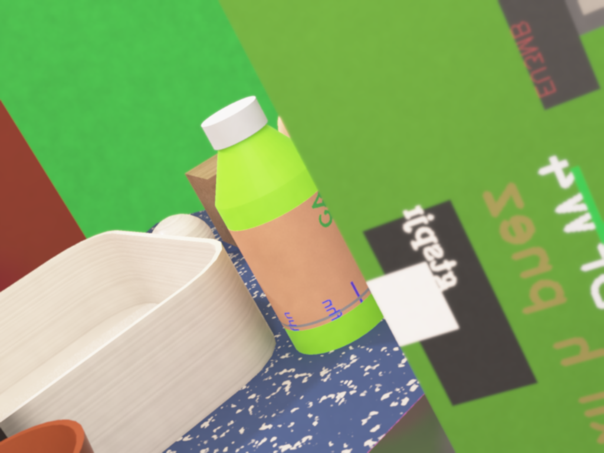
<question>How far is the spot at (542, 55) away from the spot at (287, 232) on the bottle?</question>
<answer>~281 millimeters.</answer>
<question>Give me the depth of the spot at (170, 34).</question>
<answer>~3971 millimeters.</answer>
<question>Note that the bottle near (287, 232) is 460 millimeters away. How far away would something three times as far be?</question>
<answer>1380 millimeters.</answer>
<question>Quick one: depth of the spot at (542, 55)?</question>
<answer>~190 millimeters.</answer>
